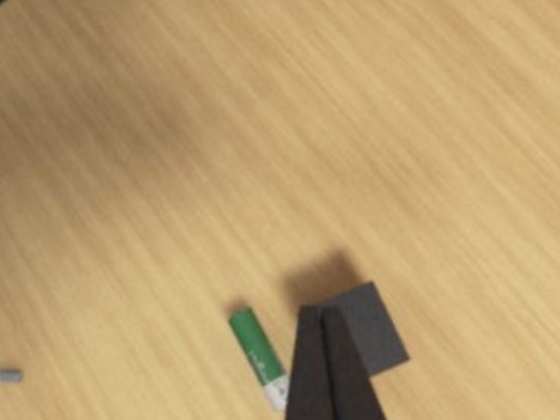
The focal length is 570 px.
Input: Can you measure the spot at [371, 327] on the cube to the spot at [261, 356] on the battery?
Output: 7.6 centimetres
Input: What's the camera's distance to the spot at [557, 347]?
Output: 35.5 centimetres
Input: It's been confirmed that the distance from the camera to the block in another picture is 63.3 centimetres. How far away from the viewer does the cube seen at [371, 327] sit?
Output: 32.4 centimetres
